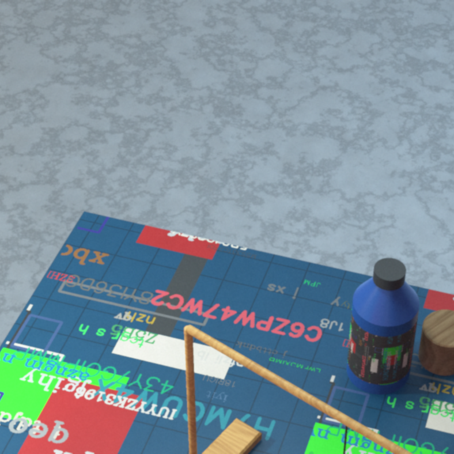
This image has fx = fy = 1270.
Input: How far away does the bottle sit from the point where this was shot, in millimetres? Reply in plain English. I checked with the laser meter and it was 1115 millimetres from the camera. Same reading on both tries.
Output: From what you told me, 1115 mm.
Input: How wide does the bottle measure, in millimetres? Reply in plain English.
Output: 58 mm wide.
